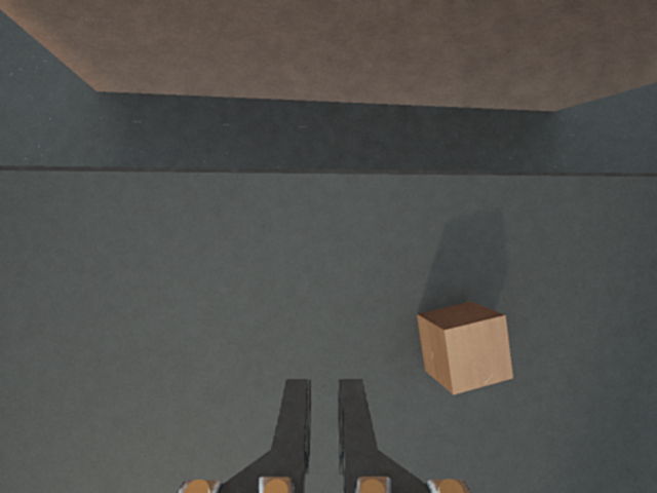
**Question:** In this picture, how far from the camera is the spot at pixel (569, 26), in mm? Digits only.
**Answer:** 650

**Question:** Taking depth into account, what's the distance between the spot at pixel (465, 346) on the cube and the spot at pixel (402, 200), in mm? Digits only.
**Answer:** 67

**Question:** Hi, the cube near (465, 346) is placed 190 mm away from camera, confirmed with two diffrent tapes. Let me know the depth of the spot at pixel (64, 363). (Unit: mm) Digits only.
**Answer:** 184

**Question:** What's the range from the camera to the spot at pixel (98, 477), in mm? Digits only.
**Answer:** 191

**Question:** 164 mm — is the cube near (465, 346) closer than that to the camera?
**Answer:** No.

